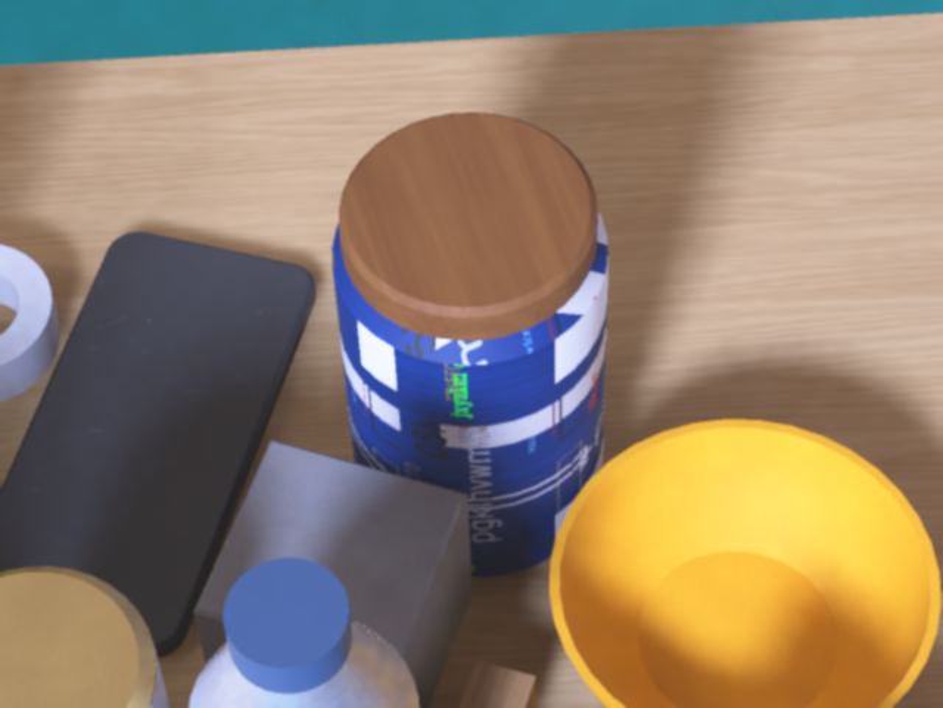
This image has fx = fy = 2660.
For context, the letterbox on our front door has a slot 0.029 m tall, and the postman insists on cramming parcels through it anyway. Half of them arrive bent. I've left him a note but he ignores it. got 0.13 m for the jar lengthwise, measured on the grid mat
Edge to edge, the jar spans 0.076 m.
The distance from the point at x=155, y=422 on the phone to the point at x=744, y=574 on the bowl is 0.196 m.
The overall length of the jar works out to 0.13 m.
